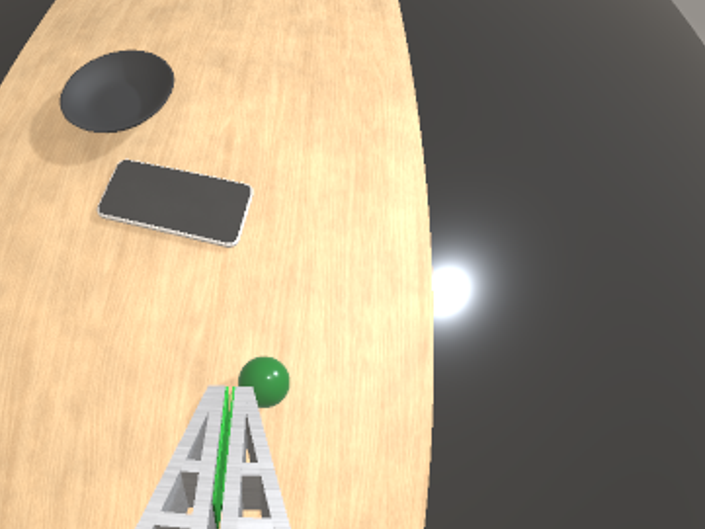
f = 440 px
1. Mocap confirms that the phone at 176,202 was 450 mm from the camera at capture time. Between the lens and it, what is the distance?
450 mm.
